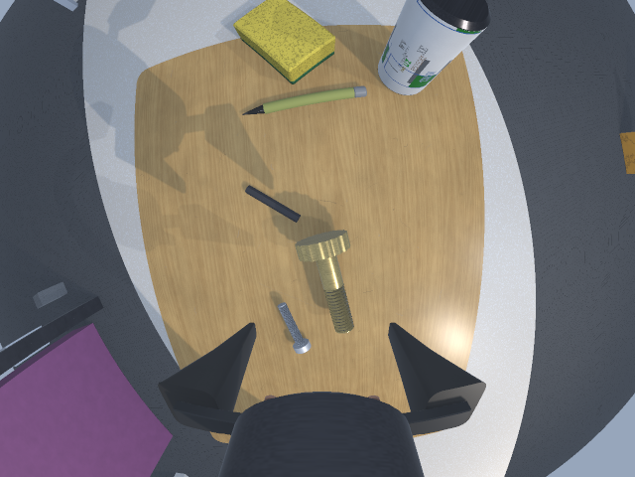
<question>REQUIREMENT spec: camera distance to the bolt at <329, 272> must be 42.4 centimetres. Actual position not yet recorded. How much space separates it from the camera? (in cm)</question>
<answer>22.3 centimetres.</answer>
